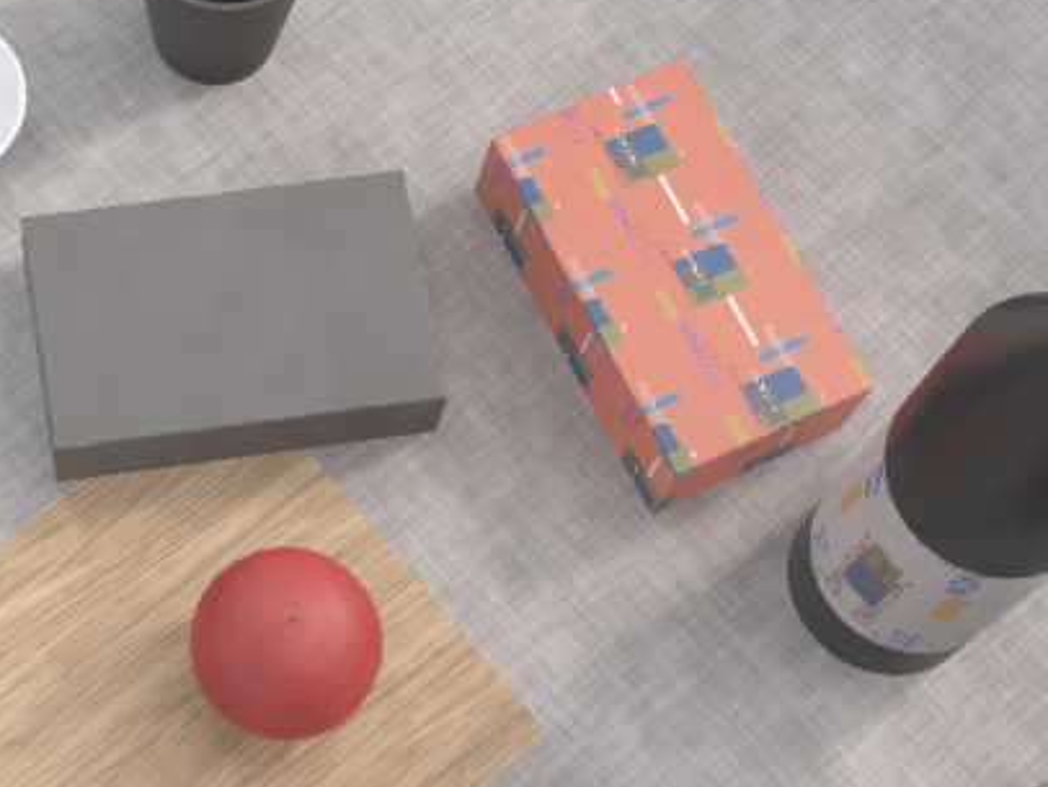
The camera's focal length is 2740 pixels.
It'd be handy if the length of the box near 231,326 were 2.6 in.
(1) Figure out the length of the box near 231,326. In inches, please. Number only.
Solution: 6.7
